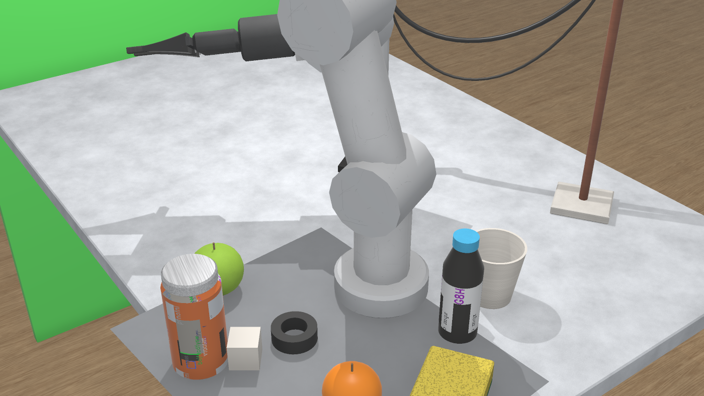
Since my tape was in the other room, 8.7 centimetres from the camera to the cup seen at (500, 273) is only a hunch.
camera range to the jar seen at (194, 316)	88.9 centimetres.
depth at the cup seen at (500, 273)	100.9 centimetres.
